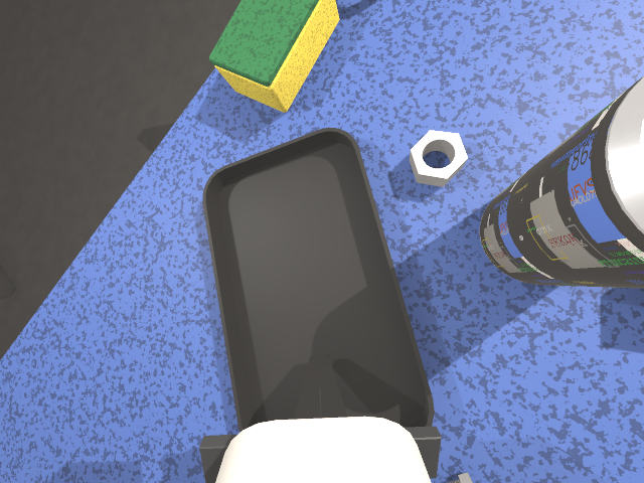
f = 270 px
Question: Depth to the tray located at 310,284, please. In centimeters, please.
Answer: 20.8

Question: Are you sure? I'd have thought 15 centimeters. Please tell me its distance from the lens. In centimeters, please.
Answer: 20.8

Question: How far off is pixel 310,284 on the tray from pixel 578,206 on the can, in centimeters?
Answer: 15.7

